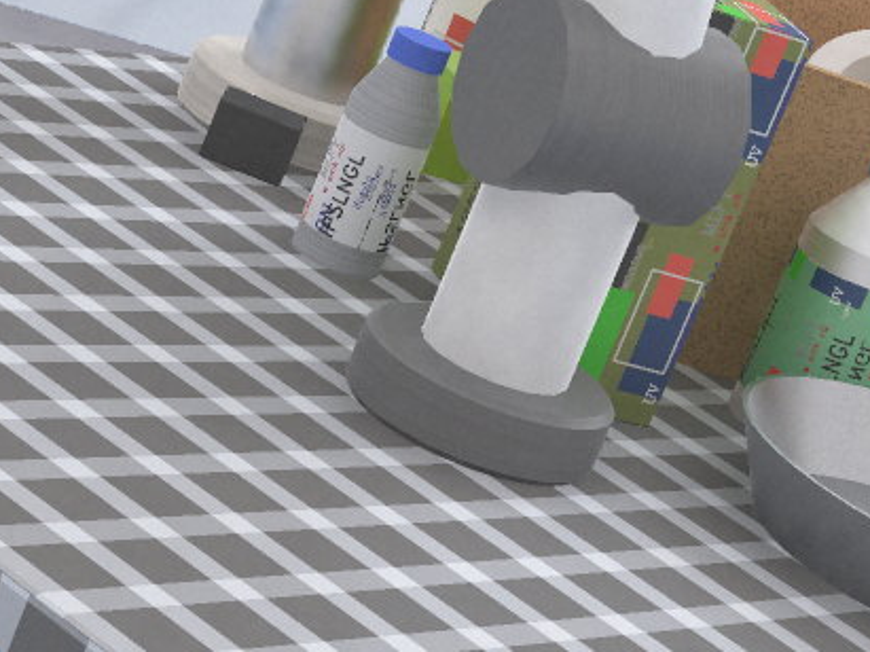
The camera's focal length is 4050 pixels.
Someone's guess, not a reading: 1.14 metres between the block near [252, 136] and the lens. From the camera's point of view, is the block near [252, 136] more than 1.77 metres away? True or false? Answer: True
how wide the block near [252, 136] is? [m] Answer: 0.04 metres
